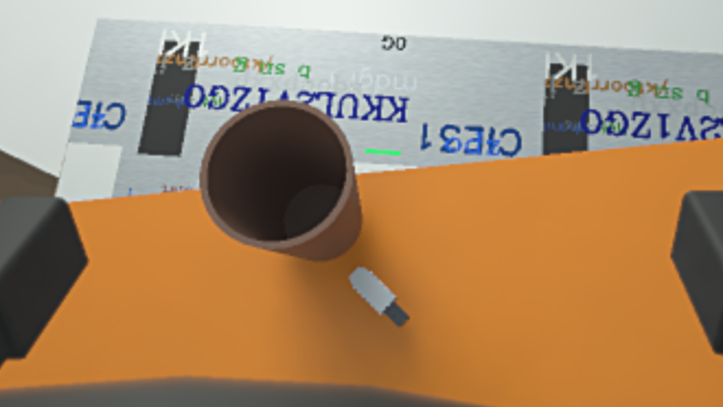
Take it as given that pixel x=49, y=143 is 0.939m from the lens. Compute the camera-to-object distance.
0.939m.
